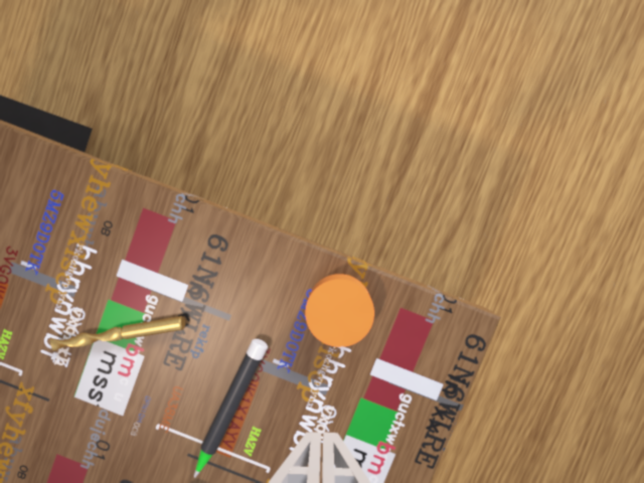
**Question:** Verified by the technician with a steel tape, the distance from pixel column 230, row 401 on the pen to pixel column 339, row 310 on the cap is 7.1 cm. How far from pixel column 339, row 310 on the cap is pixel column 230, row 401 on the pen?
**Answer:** 7.1 cm.

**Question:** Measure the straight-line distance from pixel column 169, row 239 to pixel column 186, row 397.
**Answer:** About 8.1 cm.

